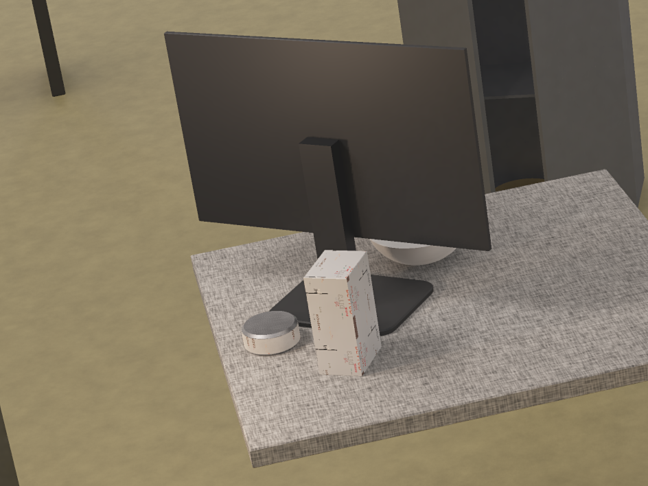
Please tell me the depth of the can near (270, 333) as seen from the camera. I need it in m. The distance between the lens and the can near (270, 333) is 3.18 metres.
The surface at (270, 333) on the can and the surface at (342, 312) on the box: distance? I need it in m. The segment joining the surface at (270, 333) on the can and the surface at (342, 312) on the box has a length of 0.17 metres.
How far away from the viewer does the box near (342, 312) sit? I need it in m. The z-distance from the camera to the box near (342, 312) is 3.05 metres.
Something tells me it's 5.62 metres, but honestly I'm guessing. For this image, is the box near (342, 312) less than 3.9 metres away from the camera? Yes
